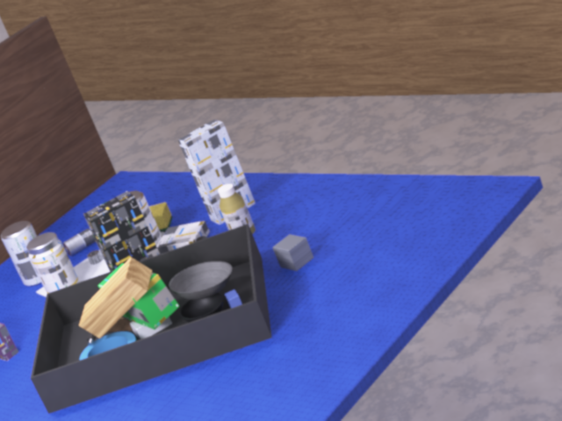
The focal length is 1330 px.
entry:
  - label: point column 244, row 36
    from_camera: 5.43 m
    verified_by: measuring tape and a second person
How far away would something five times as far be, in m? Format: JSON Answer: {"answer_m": 27.15}
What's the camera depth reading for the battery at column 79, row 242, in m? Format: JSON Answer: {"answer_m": 2.78}
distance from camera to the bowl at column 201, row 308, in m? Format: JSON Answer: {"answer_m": 2.37}
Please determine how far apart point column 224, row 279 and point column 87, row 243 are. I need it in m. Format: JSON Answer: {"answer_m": 0.56}
